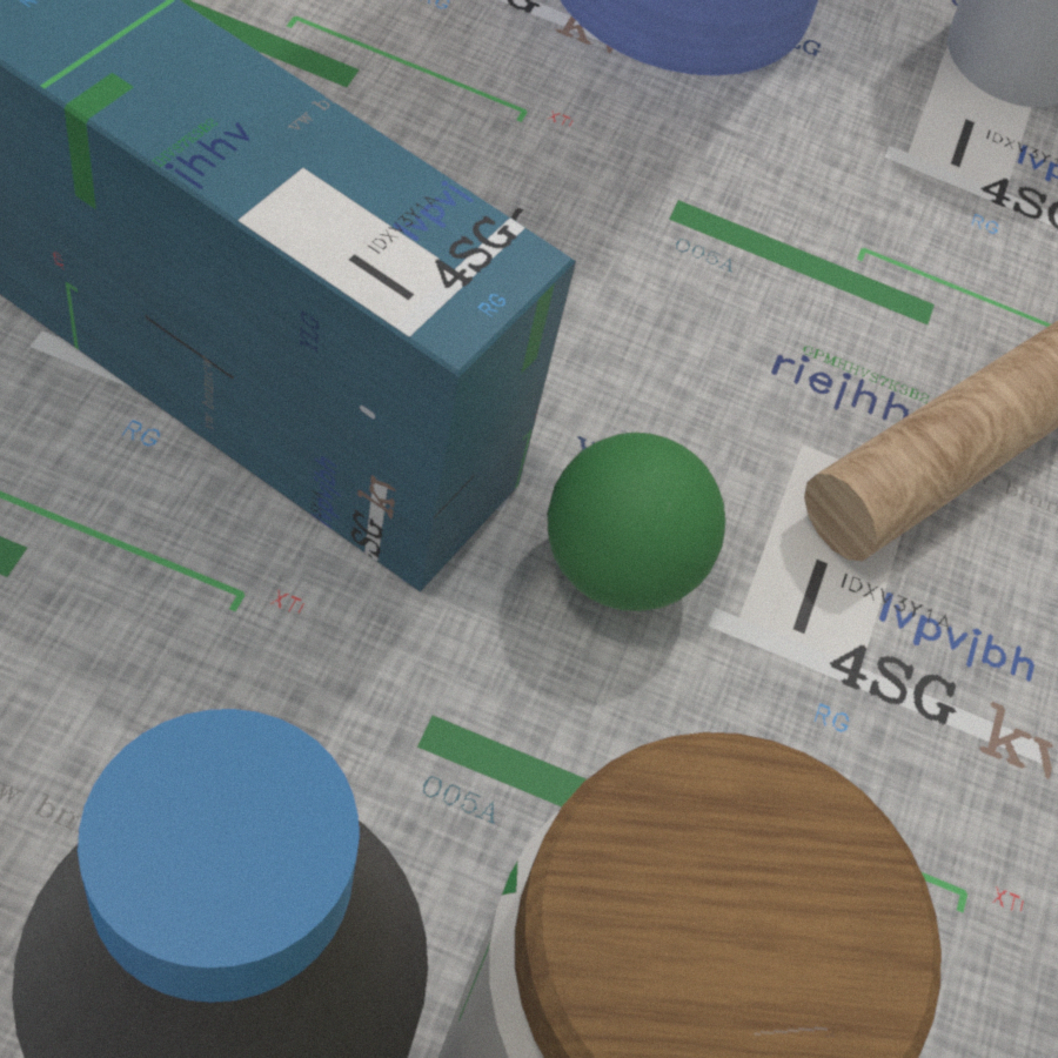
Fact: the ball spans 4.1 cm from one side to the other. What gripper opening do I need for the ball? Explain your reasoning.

Real span ≈ 4.1 cm, as given
There's nothing to calculate: the width is 4.1 cm.
